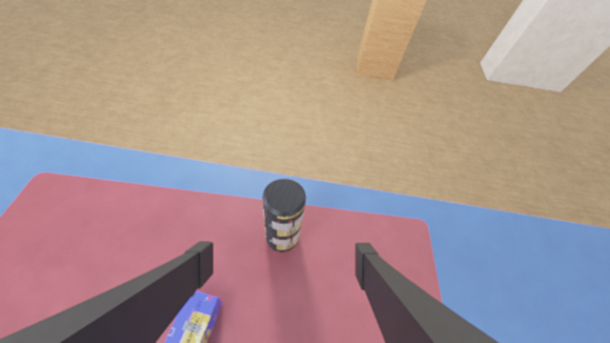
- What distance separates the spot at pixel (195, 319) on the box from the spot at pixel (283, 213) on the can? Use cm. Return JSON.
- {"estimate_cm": 17}
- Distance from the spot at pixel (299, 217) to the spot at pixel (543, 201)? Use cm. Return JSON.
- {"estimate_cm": 202}
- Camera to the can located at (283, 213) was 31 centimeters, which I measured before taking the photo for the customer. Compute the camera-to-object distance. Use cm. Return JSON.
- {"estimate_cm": 31}
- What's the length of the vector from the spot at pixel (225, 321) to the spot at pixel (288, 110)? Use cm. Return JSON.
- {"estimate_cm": 172}
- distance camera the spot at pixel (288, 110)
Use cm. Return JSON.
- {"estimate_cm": 195}
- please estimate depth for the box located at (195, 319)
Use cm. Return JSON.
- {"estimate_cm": 33}
